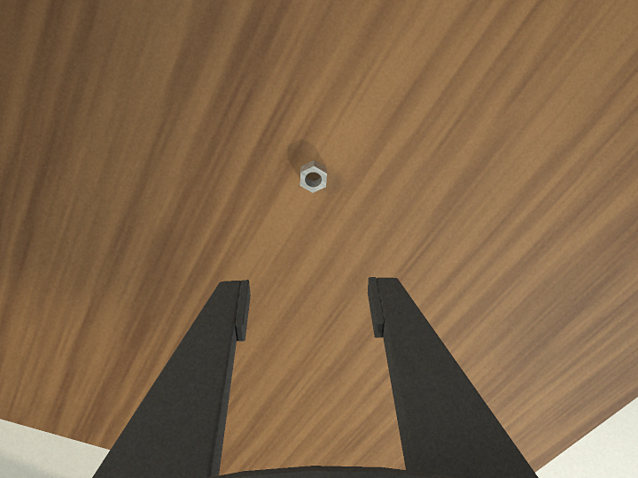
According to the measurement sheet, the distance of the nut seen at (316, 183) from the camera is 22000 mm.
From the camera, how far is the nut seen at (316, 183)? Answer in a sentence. Roughly 195 mm. The 22000 mm figure must have the wrong number or unit.
